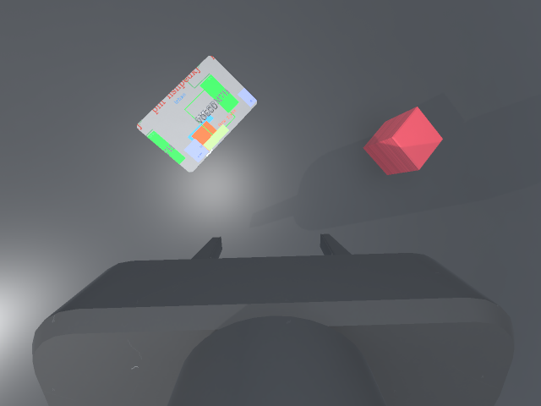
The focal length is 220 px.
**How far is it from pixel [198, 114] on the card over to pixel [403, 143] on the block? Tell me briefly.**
Estimated: 17.3 centimeters.

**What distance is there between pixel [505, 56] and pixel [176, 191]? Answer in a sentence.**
They're about 41.1 centimeters apart.

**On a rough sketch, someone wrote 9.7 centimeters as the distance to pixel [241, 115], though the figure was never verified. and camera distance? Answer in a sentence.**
The depth is 19 centimeters.

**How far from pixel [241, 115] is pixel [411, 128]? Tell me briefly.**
14.5 centimeters or so.

